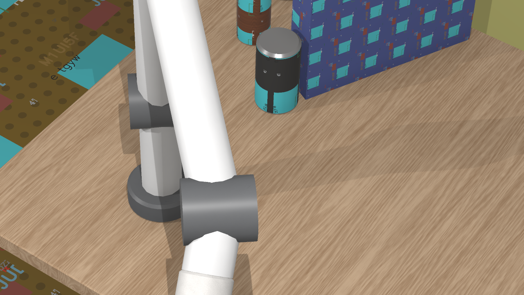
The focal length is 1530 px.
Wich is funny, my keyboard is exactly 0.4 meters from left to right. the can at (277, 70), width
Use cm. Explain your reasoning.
Depth ≈ 224.9 cm
Opposite edges: (255, 69), (299, 71)
Size in pixels = sqrt((299 - 255)^2 + (71 - 69)^2) = 44 px
Actual size = depth * size in pixels / focal length = 224.9 * 44 / 1530 = 6.5 cm
